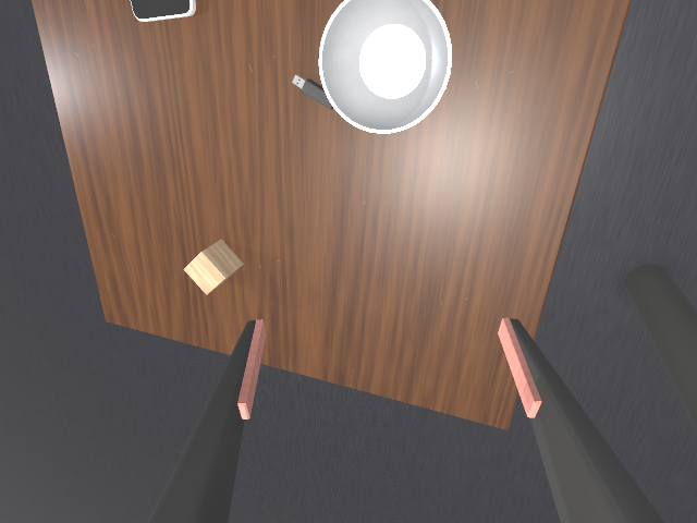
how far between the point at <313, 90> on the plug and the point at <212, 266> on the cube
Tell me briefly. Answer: Looks like 22.2 cm.
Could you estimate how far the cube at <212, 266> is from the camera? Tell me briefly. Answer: Estimated at 49.7 cm.
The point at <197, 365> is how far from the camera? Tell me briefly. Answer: Roughly 161.2 cm from the viewpoint.
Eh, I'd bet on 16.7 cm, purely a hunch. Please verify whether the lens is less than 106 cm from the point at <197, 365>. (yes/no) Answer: No.
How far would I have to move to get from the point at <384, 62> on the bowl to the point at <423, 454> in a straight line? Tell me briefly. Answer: They're about 134 cm apart.
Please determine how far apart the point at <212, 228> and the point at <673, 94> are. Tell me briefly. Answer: About 89.5 cm apart.
